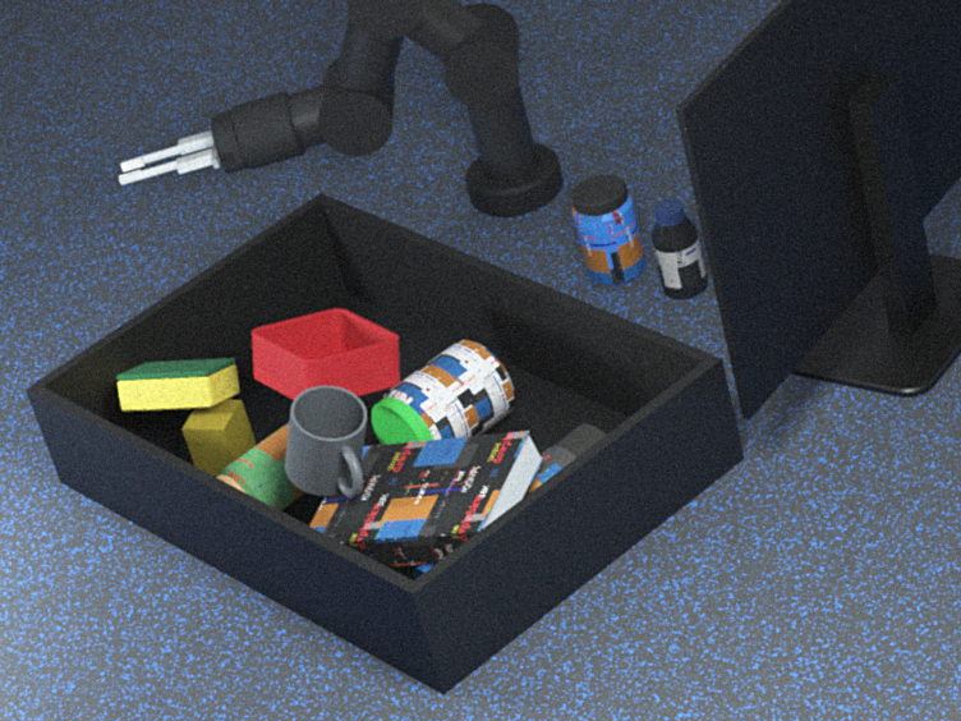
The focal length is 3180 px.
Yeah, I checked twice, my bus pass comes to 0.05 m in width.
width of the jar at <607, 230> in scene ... 0.06 m
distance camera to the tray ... 3.19 m
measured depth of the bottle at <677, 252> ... 3.26 m
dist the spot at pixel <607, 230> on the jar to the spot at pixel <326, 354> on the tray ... 0.33 m
